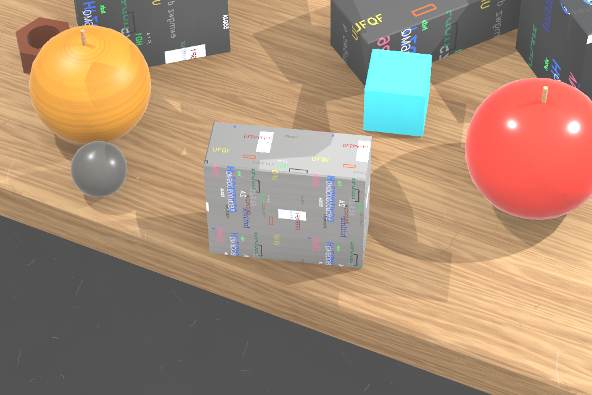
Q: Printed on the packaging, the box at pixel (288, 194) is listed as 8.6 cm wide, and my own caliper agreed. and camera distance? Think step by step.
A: Real size = 8.6 cm (from the question)
Edges: (205, 187), (369, 202)
Size in the image = sqrt((369 - 205)^2 + (202 - 187)^2) = 165 px
Focal length: about 1670 px
Depth = focal length * real size / size in the image = 1670 * 8.6 / 165 = 87.0 cm
